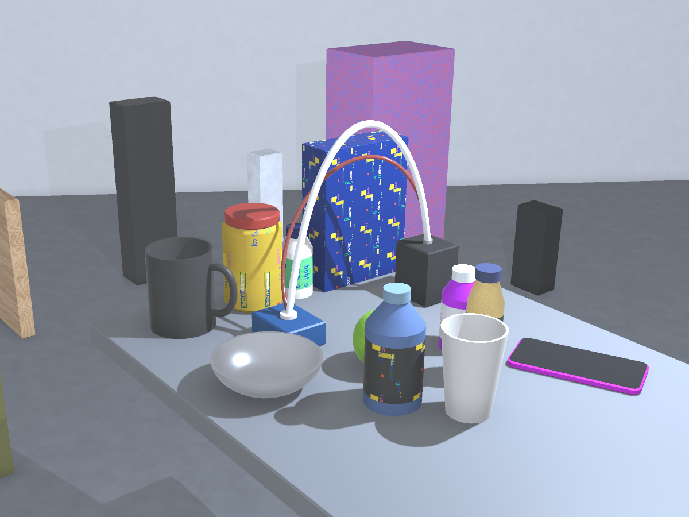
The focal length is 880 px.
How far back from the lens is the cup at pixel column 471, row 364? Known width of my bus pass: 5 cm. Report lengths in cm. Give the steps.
Physical size: about 6.0 cm
Edge pixels: (443, 368), (500, 368)
Apparent size = 500 - 443 = 57 px
Depth = focal length * physical size / apparent size = 880 * 6.0 / 57 = 92.6 cm
